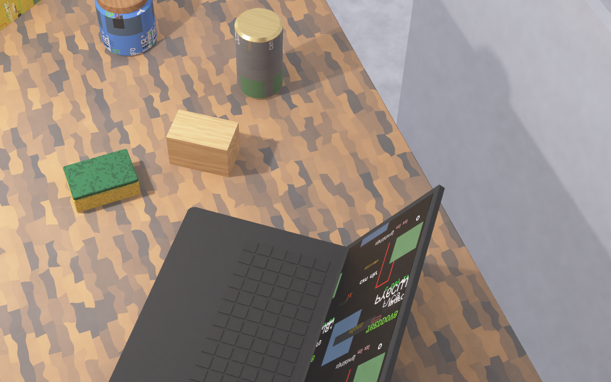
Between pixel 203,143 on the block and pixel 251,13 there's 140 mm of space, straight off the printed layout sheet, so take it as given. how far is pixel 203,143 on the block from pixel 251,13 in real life 140 mm.
